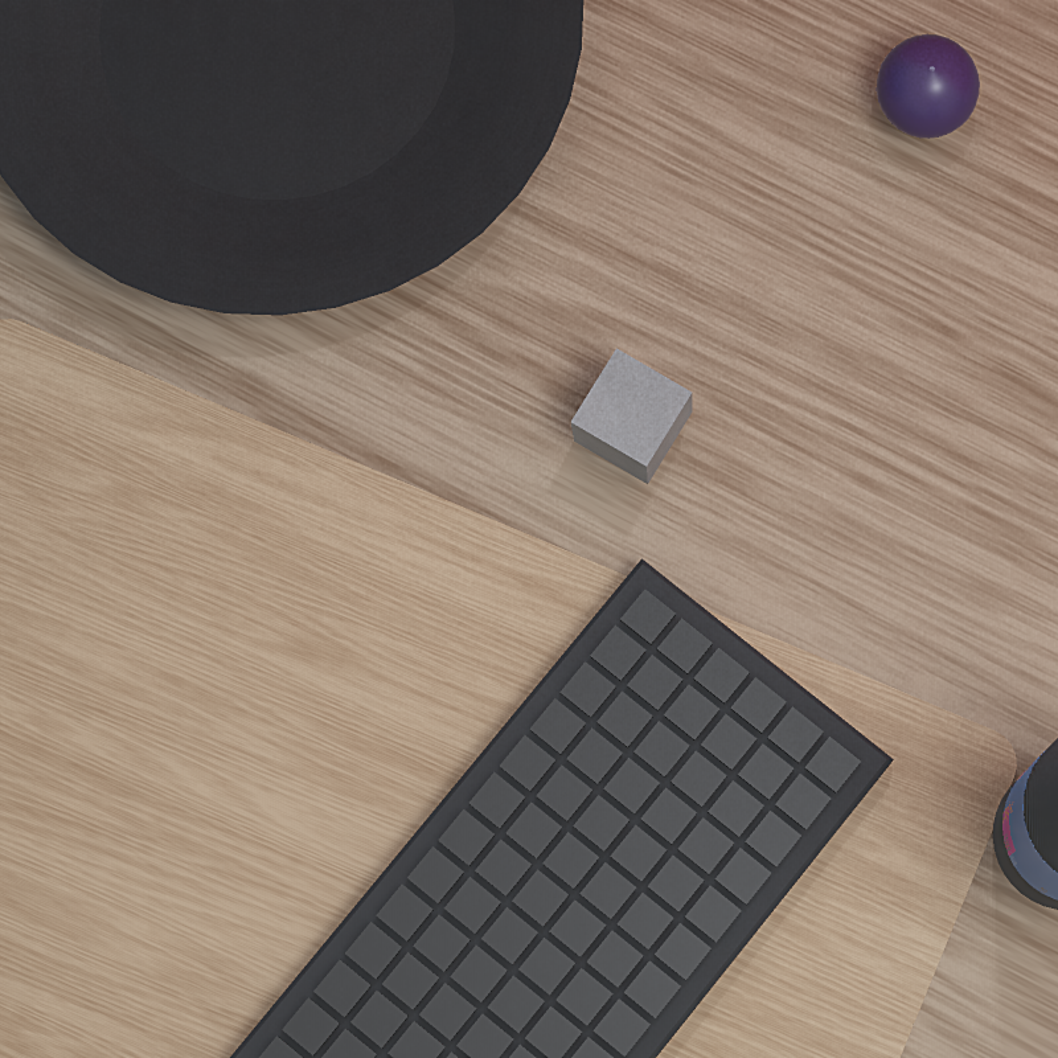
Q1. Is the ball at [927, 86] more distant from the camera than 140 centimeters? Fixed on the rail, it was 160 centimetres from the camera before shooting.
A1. Yep

